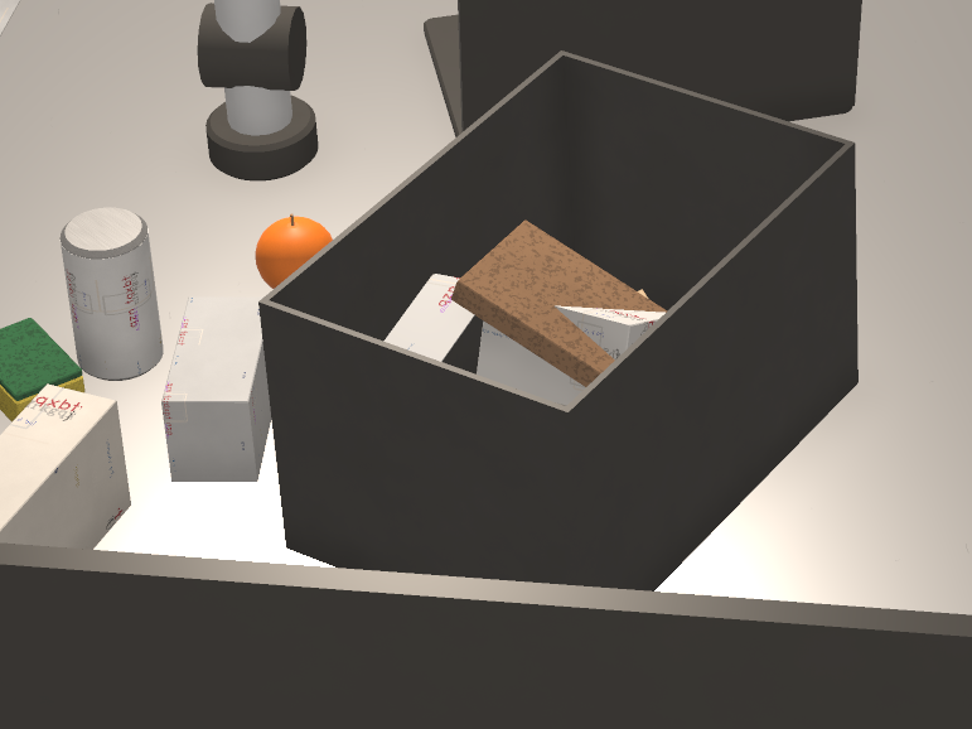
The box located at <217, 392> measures 0.08 m across.
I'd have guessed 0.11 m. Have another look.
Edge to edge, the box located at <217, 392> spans 0.08 m.
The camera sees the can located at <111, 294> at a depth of 3.18 m.
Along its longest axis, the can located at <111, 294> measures 0.13 m.
